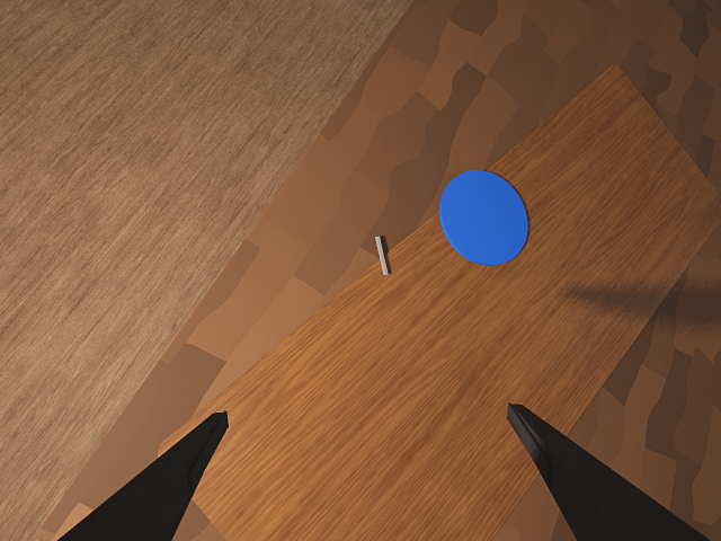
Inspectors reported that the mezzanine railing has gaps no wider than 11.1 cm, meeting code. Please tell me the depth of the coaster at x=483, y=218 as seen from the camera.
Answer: approximately 39.9 cm
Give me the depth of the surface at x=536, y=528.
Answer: approximately 35.3 cm
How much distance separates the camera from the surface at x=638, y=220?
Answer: approximately 46.7 cm
